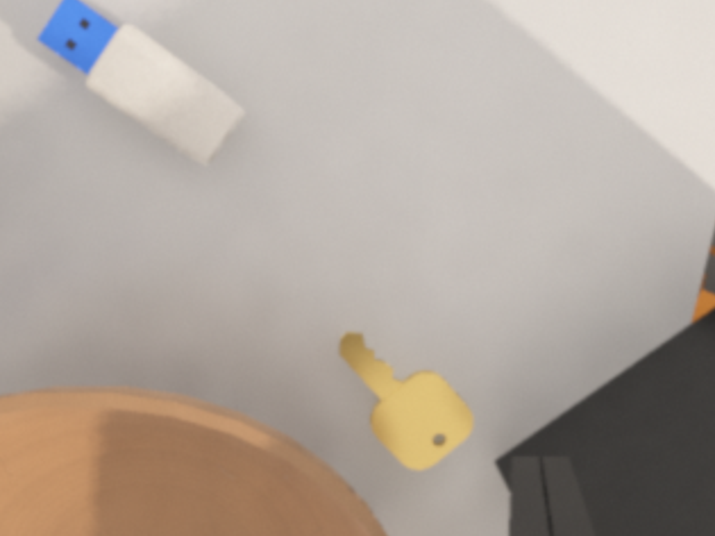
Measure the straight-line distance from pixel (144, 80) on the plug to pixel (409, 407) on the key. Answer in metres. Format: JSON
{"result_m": 0.101}

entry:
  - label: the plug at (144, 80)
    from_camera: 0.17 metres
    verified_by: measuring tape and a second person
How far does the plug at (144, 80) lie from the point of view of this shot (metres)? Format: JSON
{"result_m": 0.17}

